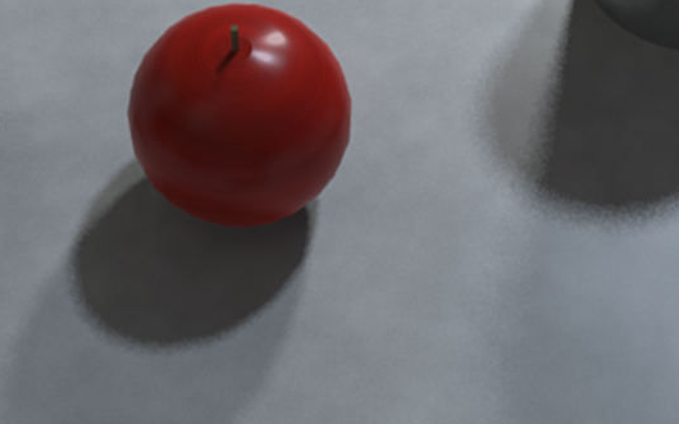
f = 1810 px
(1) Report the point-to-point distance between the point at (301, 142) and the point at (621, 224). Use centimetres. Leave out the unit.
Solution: 12
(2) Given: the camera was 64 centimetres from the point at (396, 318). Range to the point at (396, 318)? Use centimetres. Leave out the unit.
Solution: 64
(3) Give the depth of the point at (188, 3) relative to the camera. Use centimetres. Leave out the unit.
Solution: 72.3
